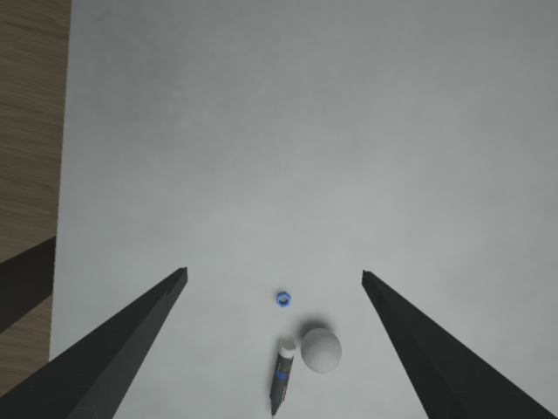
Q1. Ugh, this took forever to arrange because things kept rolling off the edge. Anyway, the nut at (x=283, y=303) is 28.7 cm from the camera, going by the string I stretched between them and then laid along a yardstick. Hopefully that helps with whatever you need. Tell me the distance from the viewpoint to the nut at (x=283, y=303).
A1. 28.7 cm

